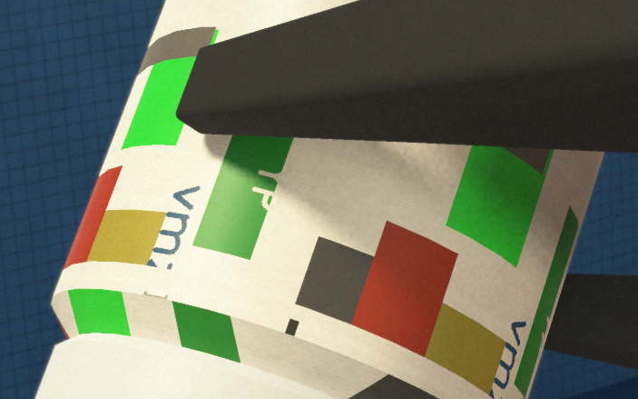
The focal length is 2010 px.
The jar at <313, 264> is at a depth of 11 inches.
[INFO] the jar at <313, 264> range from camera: 11 inches.
